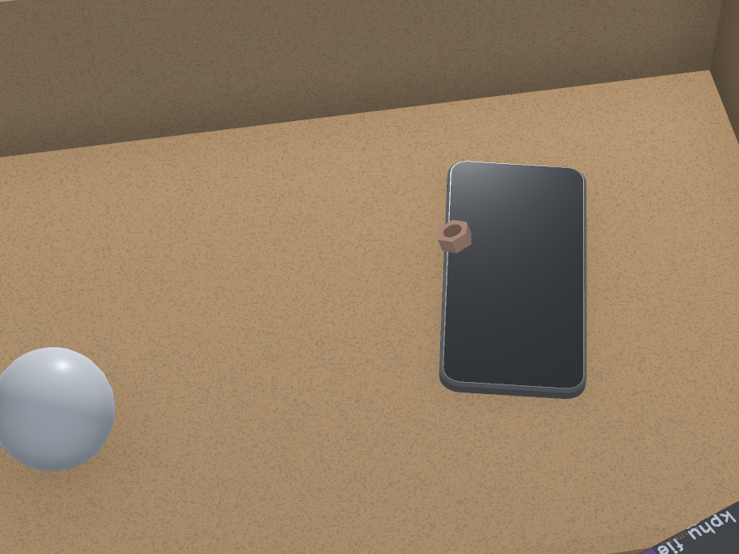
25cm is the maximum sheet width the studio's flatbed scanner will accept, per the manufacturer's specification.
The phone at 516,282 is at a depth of 150cm.
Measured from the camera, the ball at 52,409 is 137cm away.
